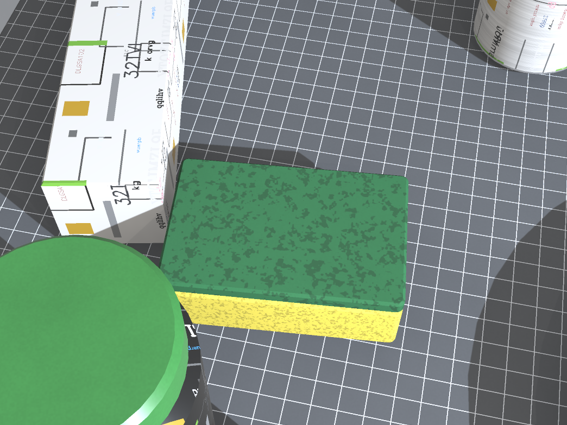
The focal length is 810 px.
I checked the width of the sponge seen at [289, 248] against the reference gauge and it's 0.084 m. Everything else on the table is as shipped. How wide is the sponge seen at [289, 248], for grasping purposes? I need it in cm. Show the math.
True size ≈ 8.4 cm (from the question)
So the width is 8.4 cm.
